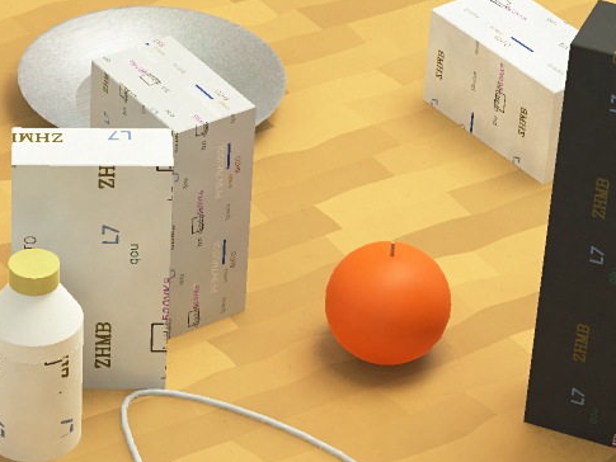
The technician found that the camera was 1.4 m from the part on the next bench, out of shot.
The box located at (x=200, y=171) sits 1.87 m from the camera.
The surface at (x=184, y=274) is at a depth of 1.91 m.
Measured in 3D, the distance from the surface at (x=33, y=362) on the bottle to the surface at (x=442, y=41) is 0.49 m.
